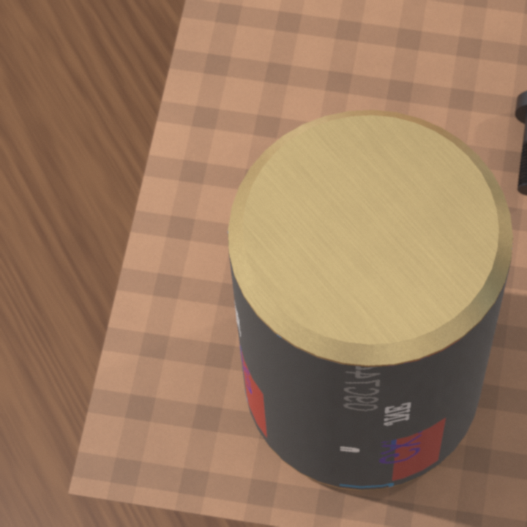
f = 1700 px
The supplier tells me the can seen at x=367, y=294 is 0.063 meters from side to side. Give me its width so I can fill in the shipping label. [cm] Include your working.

Physical size = 6.3 cm (given)
Answer: 6.3 cm
